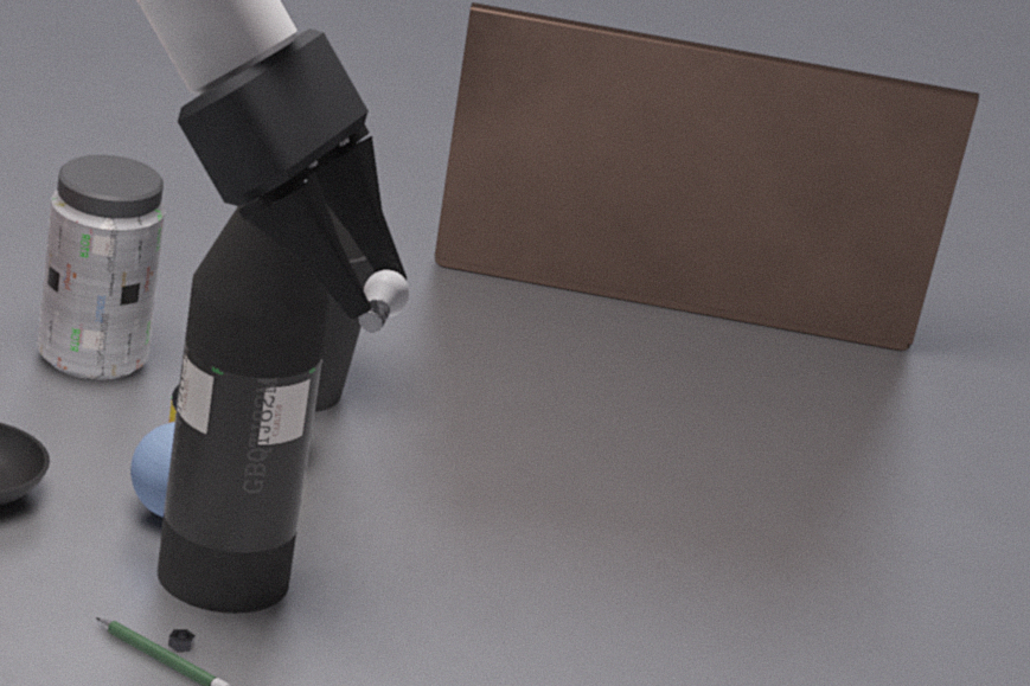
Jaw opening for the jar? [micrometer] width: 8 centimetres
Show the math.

True size = 8.0 cm, as given
No estimate is needed, so the answer is 8.0 cm.
